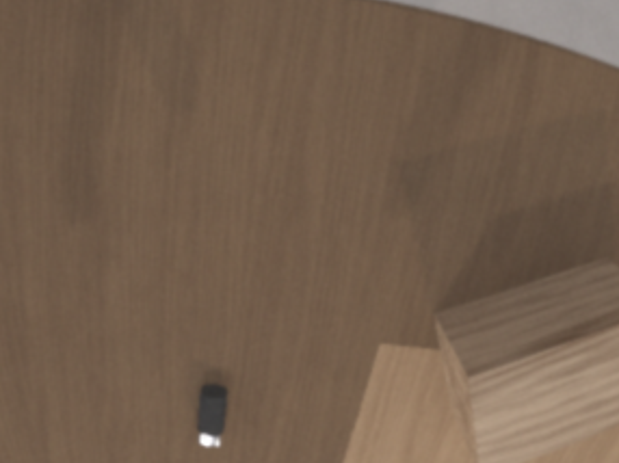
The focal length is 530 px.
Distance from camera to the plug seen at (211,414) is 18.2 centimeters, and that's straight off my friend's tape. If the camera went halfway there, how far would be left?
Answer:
9.1 centimeters
